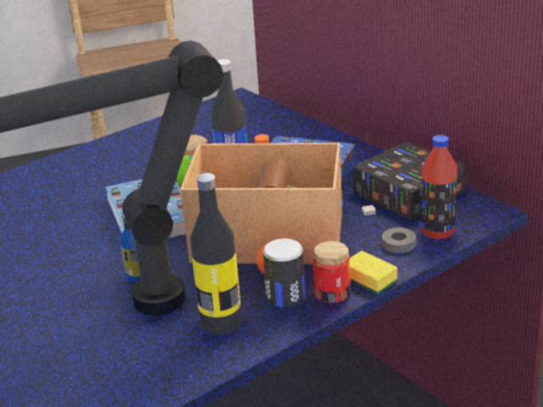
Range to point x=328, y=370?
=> 2.72m.
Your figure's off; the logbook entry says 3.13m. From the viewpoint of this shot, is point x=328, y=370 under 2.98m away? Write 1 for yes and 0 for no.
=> 0
